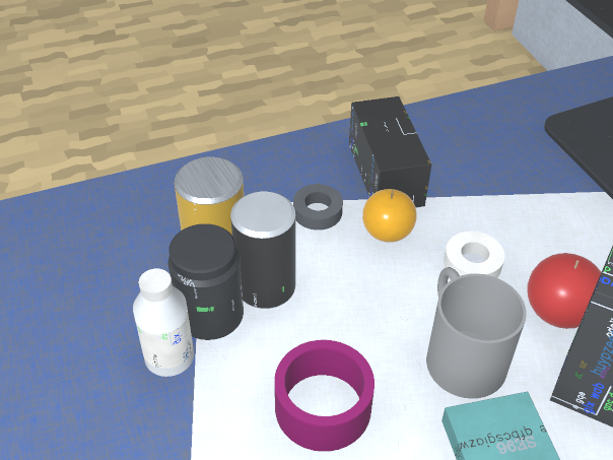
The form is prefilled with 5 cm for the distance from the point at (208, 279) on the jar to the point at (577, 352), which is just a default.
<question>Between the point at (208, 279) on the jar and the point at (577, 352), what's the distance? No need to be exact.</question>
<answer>35 cm</answer>
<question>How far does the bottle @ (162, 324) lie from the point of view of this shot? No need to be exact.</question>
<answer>78 cm</answer>
